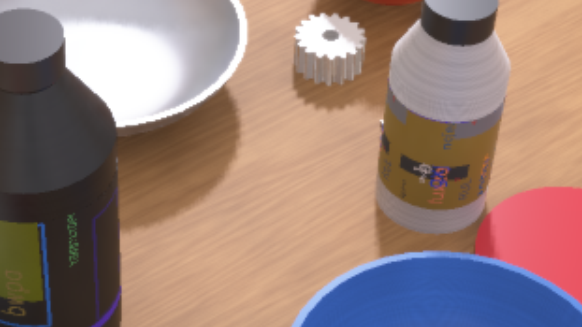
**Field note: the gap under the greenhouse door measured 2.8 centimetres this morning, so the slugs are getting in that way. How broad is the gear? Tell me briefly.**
Measured across, the gear comes to 3.4 centimetres.

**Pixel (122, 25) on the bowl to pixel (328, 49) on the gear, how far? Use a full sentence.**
A straight line from pixel (122, 25) on the bowl to pixel (328, 49) on the gear would be 10.4 centimetres long.

